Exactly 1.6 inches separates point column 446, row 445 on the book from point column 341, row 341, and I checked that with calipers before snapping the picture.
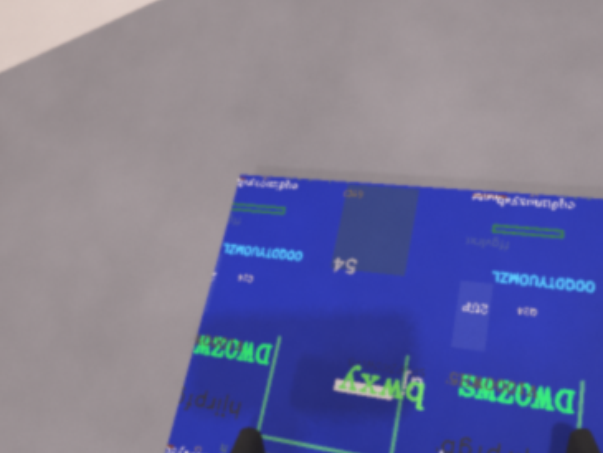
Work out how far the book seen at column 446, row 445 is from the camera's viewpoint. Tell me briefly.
4.3 inches.
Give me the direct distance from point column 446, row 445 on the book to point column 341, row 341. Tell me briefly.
It comes to 1.6 inches.
